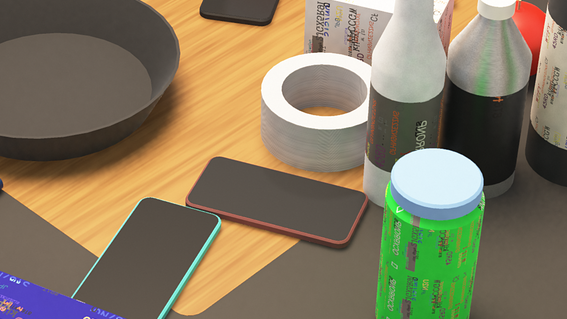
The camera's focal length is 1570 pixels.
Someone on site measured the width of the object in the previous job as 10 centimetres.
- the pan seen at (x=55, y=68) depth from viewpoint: 146.4 centimetres
